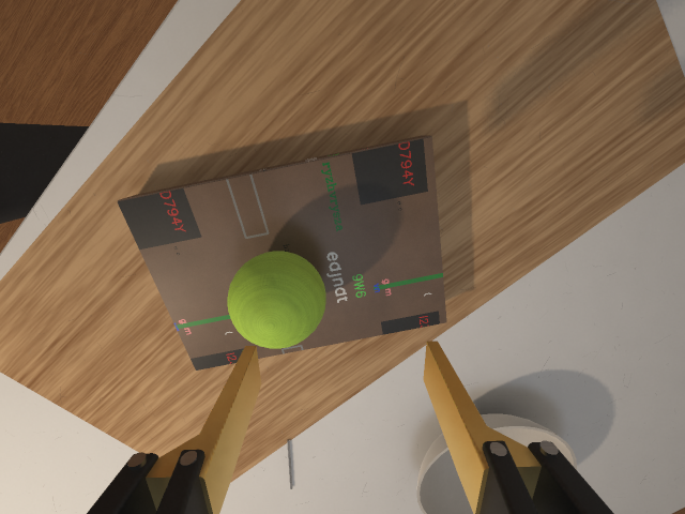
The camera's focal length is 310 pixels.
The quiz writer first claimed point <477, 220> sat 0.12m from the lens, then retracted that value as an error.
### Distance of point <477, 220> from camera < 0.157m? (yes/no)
no

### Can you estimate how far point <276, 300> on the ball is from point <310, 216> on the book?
0.074m

